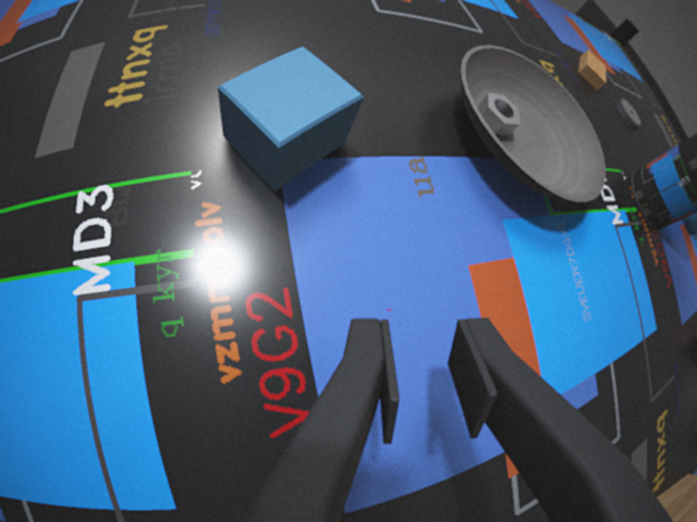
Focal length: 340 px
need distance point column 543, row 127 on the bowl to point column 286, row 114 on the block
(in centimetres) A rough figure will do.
21 cm

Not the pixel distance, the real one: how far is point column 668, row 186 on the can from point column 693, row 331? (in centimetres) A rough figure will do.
18 cm

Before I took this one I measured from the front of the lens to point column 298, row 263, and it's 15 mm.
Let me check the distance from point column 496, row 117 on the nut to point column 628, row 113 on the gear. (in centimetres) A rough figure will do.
29 cm

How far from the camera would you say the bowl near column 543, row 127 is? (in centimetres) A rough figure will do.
22 cm

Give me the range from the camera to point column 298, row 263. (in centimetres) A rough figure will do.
About 15 cm, going by the photo. Is 15 mm a typo?

